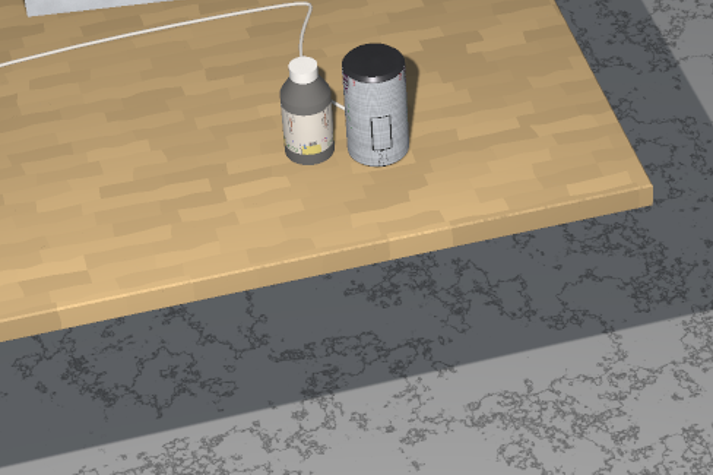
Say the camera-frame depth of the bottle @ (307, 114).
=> About 2.55 m.
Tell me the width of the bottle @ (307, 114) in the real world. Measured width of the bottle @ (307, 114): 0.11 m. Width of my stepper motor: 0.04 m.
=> 0.11 m.
